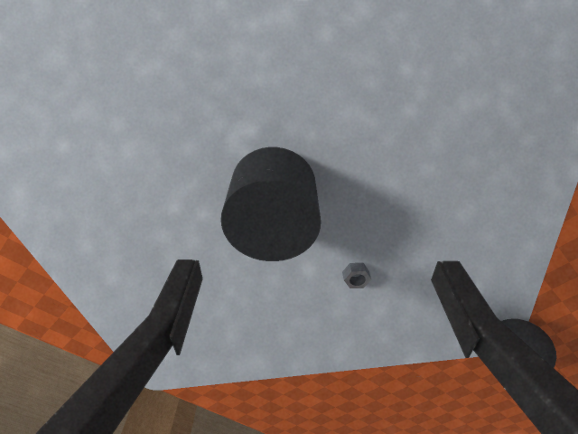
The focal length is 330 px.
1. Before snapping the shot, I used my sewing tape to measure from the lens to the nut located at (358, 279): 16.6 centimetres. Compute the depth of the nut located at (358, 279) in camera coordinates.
16.6 centimetres.
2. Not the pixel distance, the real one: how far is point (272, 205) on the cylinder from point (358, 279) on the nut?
7.6 centimetres.
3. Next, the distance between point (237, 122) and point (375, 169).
5.7 centimetres.
